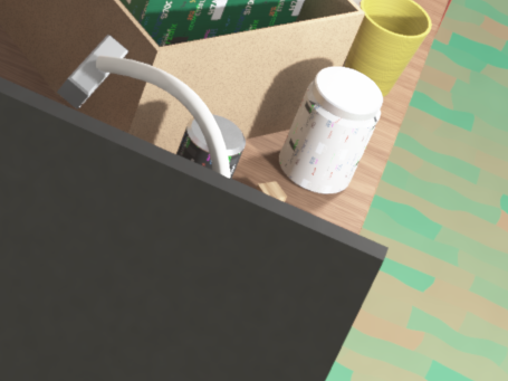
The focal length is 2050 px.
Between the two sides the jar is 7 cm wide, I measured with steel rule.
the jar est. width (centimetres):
7
